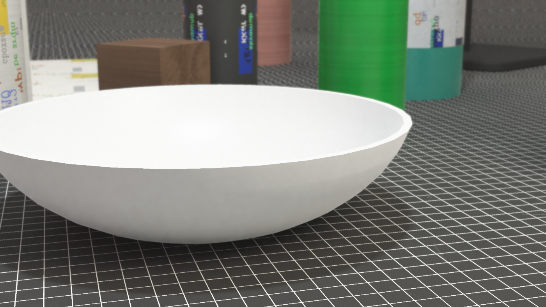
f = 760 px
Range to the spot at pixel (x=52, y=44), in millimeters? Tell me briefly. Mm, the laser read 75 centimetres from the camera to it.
It's 750 millimetres away.
